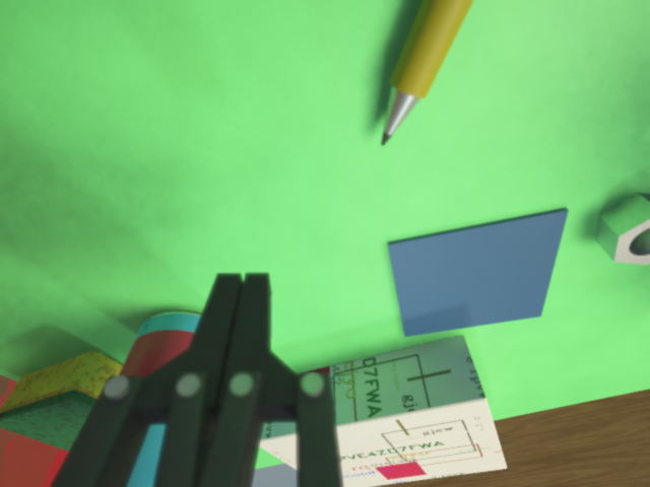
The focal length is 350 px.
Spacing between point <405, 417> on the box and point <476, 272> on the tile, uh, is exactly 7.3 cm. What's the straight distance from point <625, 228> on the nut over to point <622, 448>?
43.9 cm
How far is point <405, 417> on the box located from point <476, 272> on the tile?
7.3 cm
